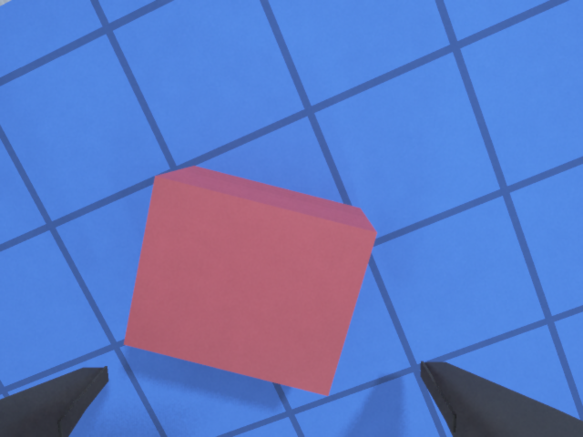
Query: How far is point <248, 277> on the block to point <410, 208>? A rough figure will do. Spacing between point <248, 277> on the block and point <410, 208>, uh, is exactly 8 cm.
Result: 8 cm.
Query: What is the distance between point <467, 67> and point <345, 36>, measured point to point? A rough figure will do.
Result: 5 cm.
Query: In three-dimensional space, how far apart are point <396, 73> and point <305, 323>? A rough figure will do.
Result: 10 cm.
